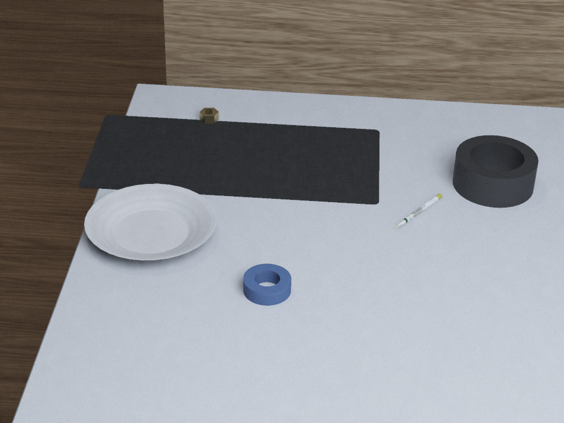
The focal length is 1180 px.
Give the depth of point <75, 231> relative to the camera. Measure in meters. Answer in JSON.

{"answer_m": 3}

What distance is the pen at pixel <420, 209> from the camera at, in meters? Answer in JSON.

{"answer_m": 1.6}

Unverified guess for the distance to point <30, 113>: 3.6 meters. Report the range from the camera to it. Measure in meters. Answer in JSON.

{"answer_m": 3.4}

